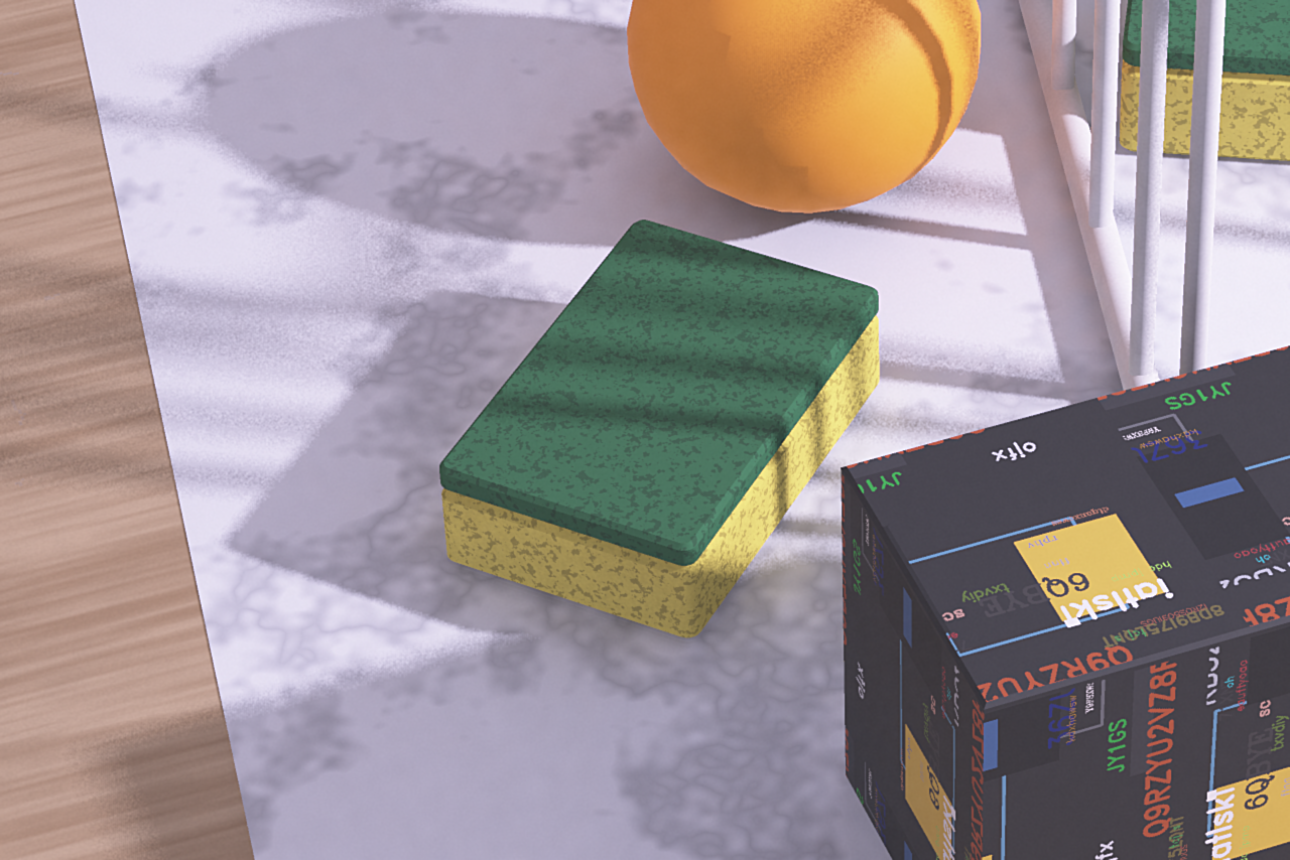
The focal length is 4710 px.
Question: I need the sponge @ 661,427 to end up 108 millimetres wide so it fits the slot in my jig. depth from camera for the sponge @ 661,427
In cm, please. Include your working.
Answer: Real size ~ 6.1 cm
Edges: (541, 337), (785, 512)
Apparent size = sqrt((785 - 541)**2 + (512 - 337)**2) = 300 px
Distance = focal length * real size / apparent size = 4710 * 6.1 / 300 = 95.8 cm
